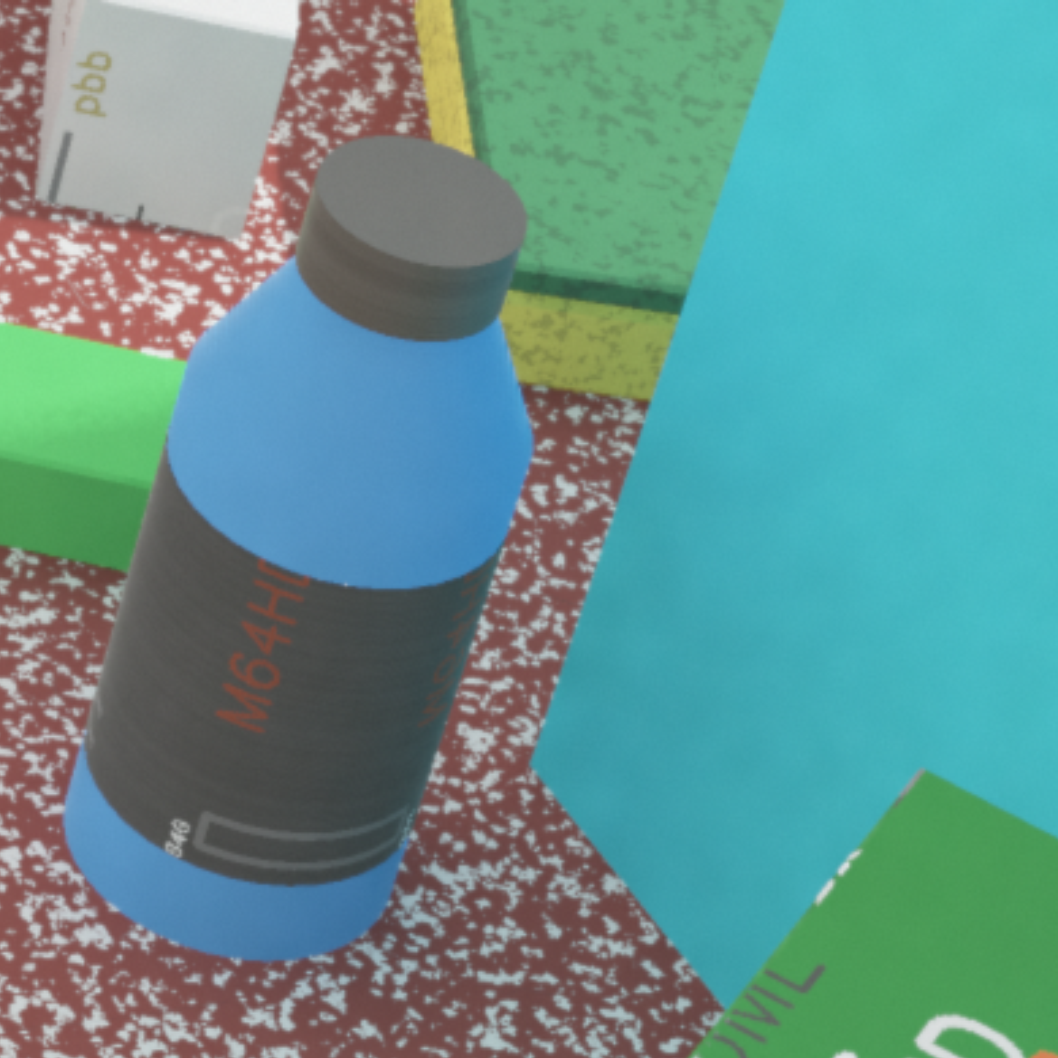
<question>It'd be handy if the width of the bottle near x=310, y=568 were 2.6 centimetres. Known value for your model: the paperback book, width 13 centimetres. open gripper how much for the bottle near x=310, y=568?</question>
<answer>5 centimetres</answer>
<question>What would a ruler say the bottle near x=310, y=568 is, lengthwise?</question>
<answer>12.7 centimetres</answer>
